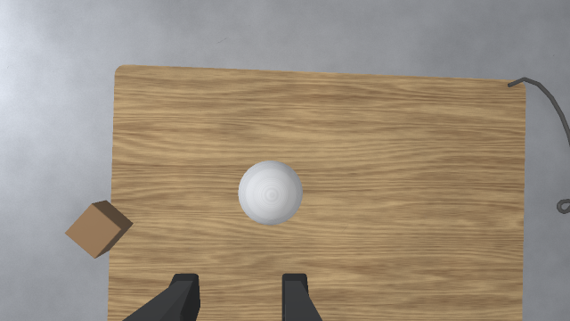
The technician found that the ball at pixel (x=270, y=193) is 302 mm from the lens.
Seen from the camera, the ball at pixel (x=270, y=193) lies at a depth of 302 mm.
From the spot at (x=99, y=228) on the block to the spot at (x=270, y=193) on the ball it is 141 mm.
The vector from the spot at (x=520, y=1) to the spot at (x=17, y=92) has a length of 465 mm.
